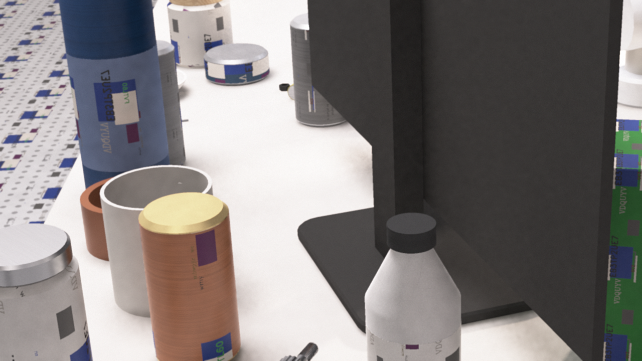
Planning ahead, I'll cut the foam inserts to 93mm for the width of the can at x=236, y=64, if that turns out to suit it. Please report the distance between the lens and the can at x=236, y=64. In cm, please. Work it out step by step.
Real size ≈ 8.3 cm
Opposite edges: (204, 66), (268, 62)
Size in pixels = √((268 - 204)² + (66 - 62)²) = 64 px
Focal length ≈ 1140 px
Distance from the camera = focal length · real size / size in pixels = 1140 · 8.3 / 64 = 147.8 cm
